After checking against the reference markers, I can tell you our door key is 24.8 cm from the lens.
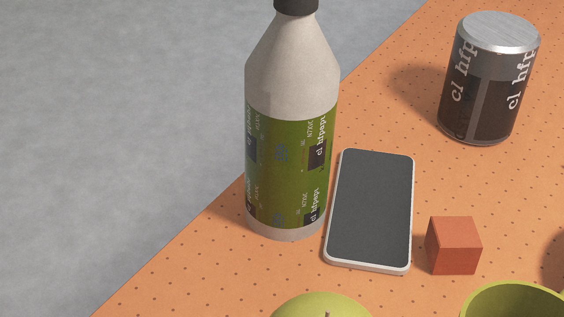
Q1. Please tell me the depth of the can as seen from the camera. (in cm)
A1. approx. 59.4 cm

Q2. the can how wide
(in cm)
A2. approx. 7.2 cm

